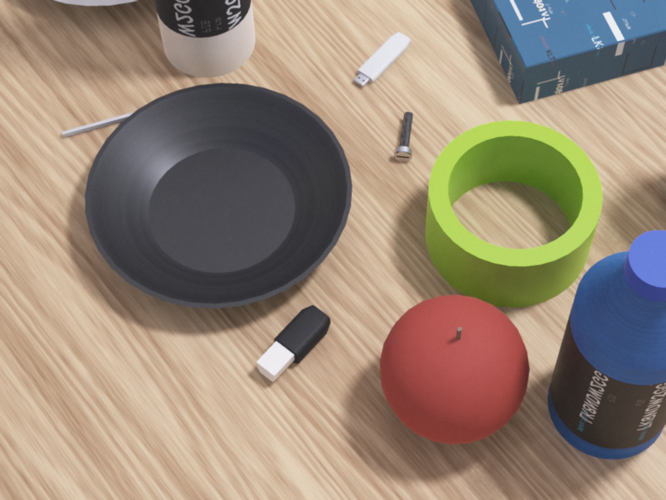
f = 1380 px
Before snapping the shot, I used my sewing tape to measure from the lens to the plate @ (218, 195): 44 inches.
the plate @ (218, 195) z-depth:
44 inches
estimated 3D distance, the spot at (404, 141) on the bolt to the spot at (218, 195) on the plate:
6.3 inches
